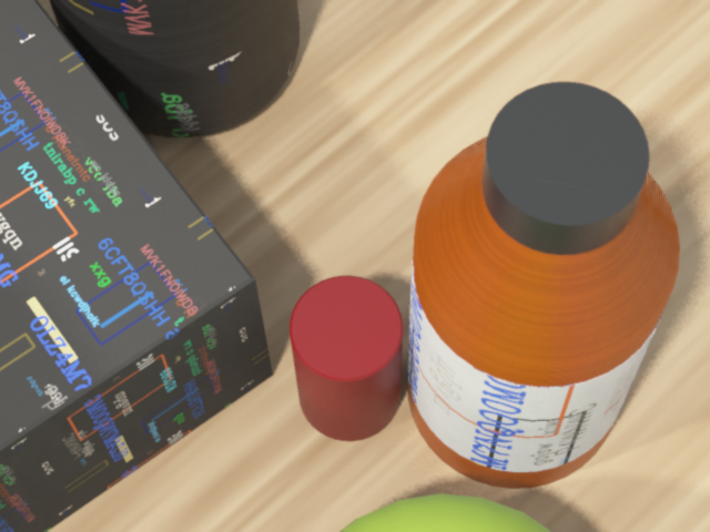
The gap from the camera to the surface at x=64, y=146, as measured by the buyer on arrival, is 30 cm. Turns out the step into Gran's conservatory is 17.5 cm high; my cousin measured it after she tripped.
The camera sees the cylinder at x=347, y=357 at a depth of 29.7 cm.
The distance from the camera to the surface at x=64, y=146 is 30 cm.
